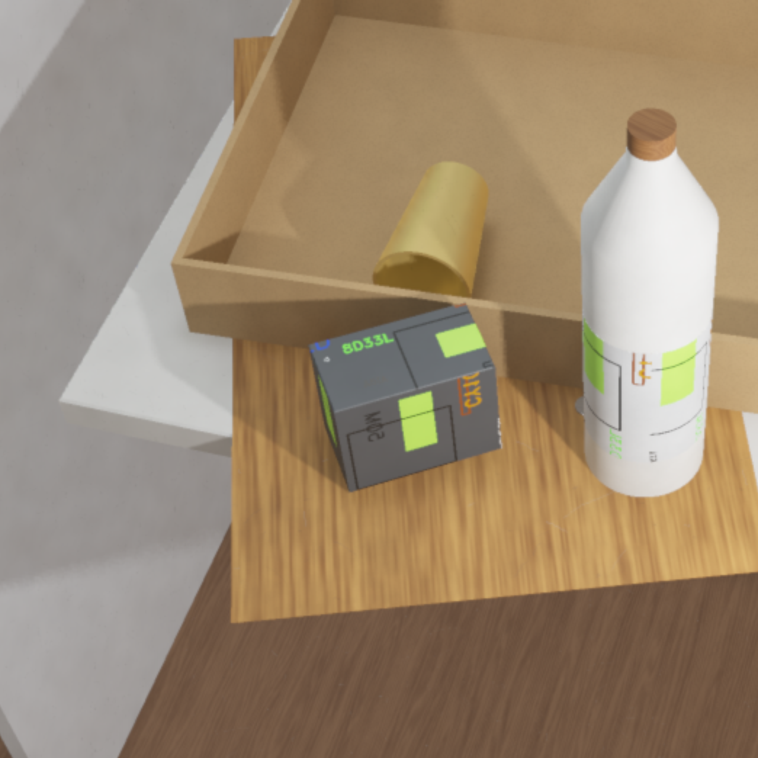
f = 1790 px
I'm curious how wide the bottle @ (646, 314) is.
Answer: 8.5 centimetres
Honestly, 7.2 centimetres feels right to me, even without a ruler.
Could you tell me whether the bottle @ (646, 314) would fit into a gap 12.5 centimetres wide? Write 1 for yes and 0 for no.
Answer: 1
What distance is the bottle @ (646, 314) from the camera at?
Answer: 115.1 centimetres
